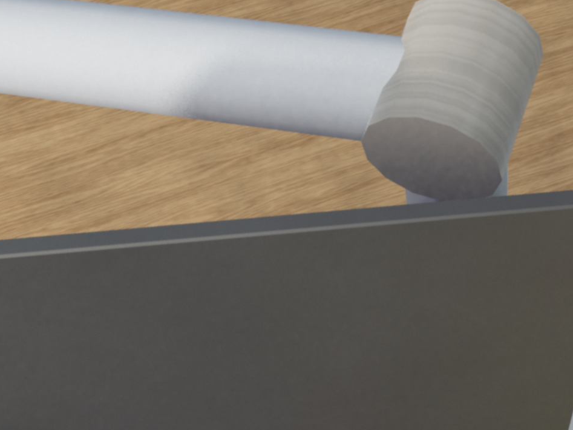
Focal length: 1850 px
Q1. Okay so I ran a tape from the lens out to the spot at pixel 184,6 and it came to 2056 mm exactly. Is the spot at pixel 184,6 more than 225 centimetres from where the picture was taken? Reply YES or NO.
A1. NO.

